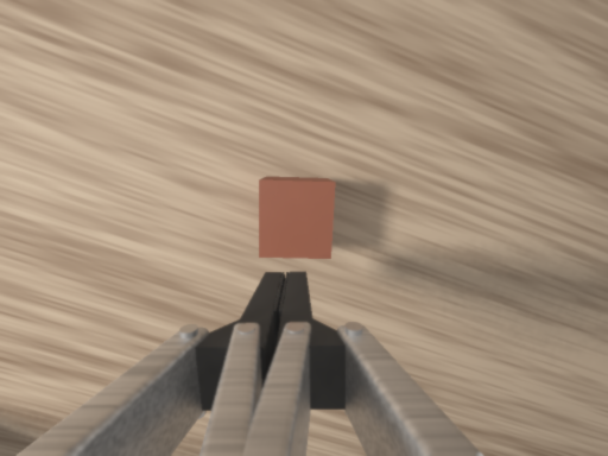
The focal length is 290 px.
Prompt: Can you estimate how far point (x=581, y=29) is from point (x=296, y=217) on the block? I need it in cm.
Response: Roughly 19.4 centimetres.

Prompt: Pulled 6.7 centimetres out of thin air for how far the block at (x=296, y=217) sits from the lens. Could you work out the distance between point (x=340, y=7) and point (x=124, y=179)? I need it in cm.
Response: My estimate is 16 centimetres.

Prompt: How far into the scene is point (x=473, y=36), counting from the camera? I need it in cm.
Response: 16.1 centimetres, roughly.

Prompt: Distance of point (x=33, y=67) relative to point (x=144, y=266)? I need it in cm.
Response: About 12.8 centimetres, straight-line.

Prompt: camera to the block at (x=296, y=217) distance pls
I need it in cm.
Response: About 14.6 centimetres.

